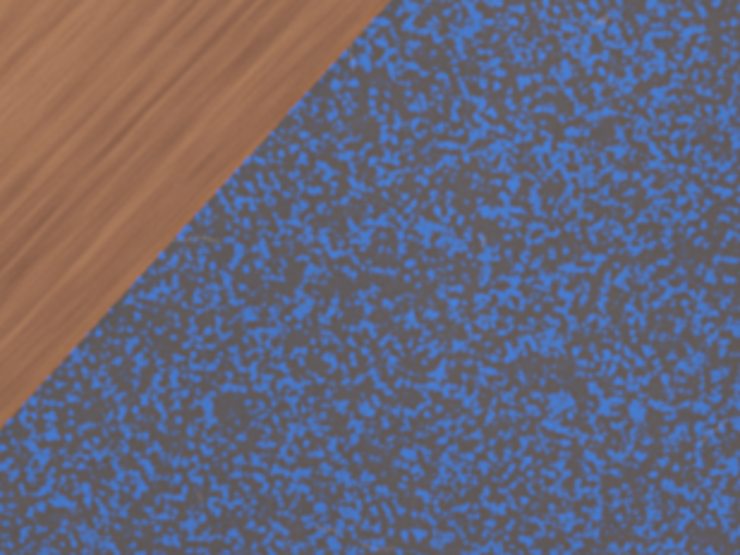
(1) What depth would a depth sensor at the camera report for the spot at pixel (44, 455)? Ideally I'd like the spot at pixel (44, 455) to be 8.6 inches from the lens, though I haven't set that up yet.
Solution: The spot at pixel (44, 455) sits 8.8 inches from the camera.
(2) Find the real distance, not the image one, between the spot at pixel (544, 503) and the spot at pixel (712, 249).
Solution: In the real scene, the spot at pixel (544, 503) and the spot at pixel (712, 249) are separated by 1.8 inches, point to point.
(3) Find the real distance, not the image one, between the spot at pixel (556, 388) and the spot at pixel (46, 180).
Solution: Measured in 3D, the distance from the spot at pixel (556, 388) to the spot at pixel (46, 180) is 3.3 inches.
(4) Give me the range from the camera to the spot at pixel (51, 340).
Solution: The depth at the spot at pixel (51, 340) is 8.8 inches.
